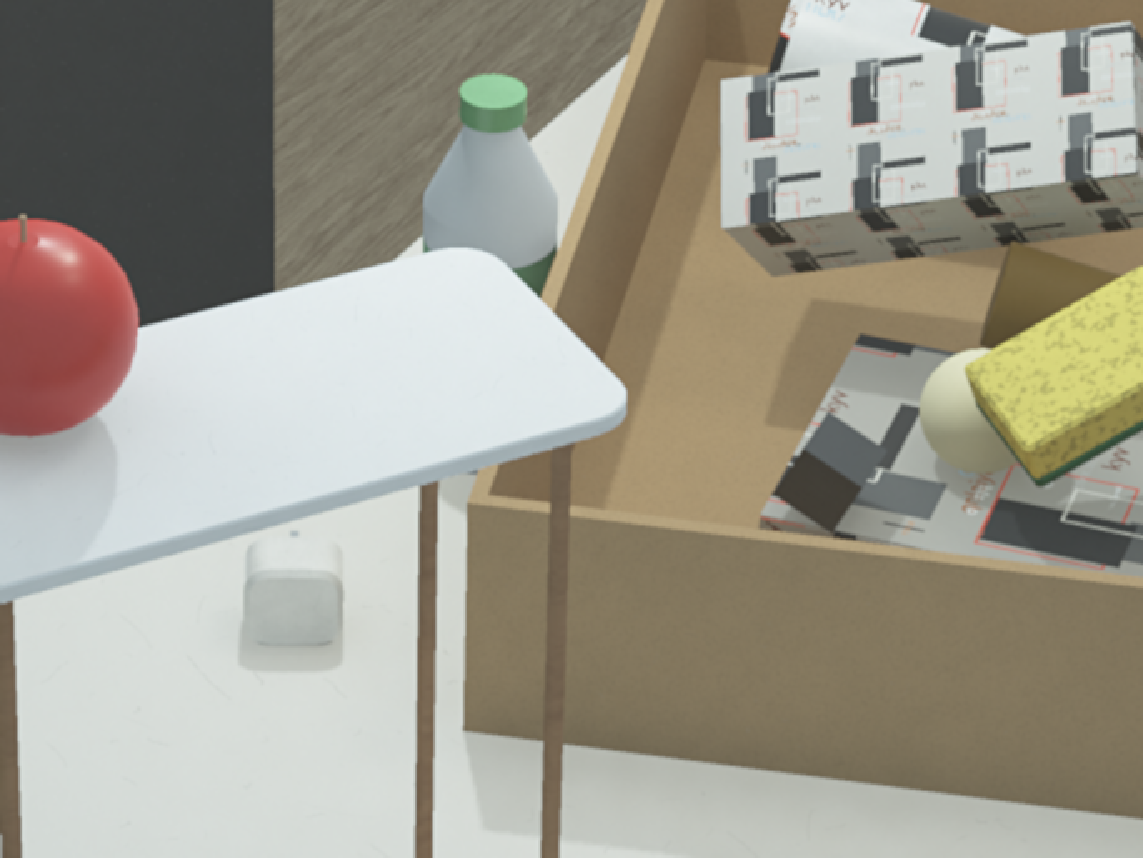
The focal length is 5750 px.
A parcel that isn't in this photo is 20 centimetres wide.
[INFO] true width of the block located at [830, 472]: 3 centimetres.
